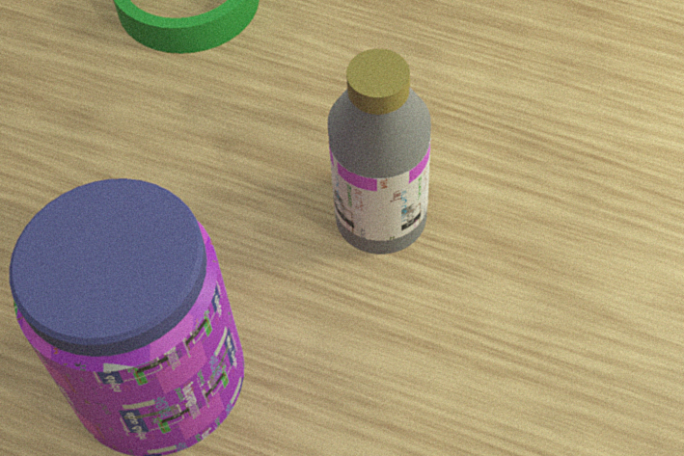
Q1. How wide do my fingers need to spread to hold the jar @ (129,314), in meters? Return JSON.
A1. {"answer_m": 0.082}

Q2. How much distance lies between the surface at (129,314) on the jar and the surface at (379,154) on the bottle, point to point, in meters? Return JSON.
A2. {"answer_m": 0.147}

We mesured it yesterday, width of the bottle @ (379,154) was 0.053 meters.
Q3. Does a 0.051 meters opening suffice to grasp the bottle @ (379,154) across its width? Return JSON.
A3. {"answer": false}

